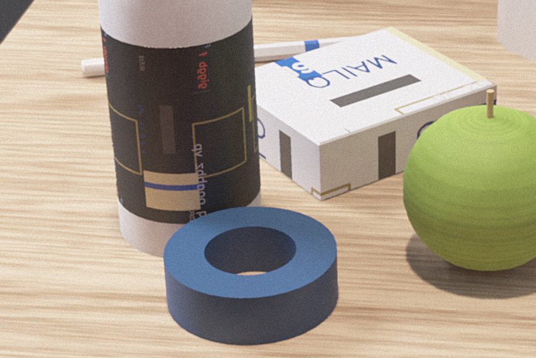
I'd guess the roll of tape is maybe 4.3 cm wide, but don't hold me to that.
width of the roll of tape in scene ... 5.9 cm.
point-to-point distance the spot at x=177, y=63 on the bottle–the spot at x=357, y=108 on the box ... 10.6 cm.
